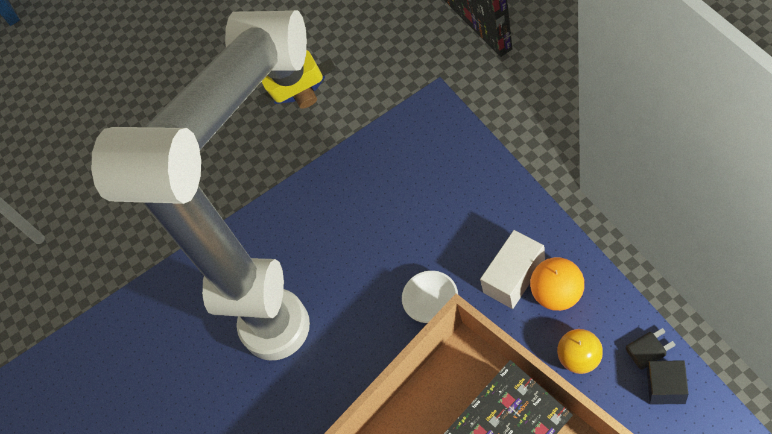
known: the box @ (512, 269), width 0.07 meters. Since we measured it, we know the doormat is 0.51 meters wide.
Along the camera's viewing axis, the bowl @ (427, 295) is 1.6 meters out.
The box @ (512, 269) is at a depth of 1.53 meters.
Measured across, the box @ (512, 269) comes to 0.07 meters.
